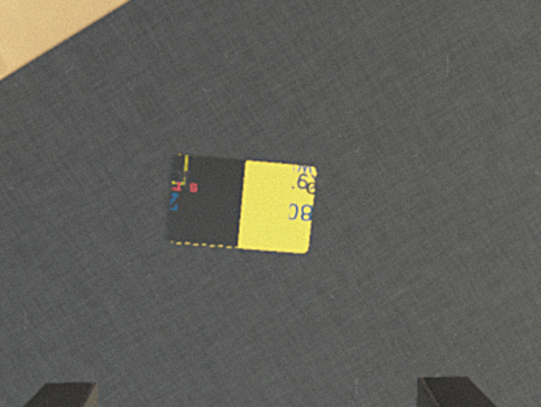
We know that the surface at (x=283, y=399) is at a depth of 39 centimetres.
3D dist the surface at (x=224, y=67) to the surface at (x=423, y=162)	12 centimetres
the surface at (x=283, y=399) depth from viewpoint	39 centimetres
